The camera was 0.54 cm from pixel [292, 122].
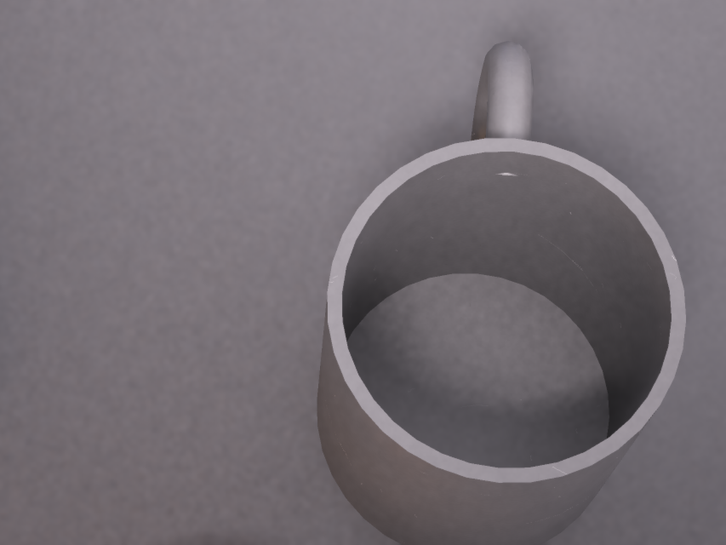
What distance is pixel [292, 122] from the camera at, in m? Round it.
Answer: It looks closer to 0.54 meters, so I'd double-check that 0.54 cm.
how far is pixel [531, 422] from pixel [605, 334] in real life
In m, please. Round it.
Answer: About 0.03 meters.
